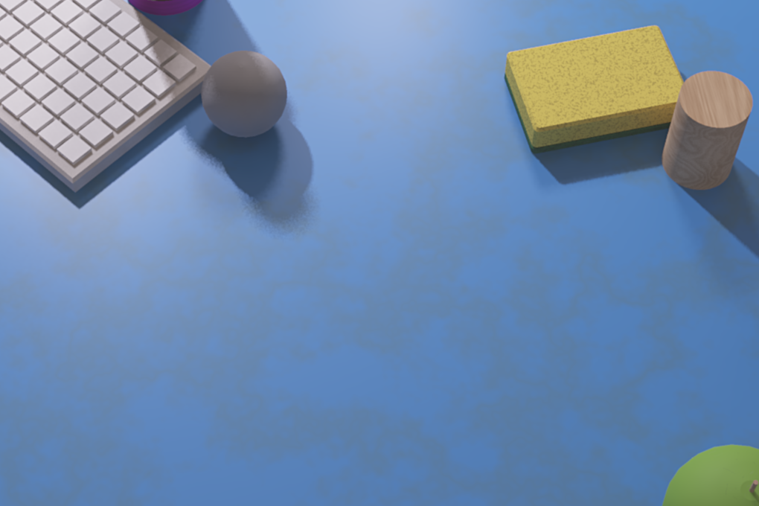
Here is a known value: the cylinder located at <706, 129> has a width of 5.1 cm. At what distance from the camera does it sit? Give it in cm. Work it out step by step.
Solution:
Real span = 5.1 cm (your figure)
Edge pixels: (672, 118), (740, 141)
Apparent span = sqrt((740 - 672)^2 + (141 - 118)^2) = 72 px
Focal length ≈ 1510 px
Depth = focal length * real span / apparent span = 1510 * 5.1 / 72 = 107.0 cm
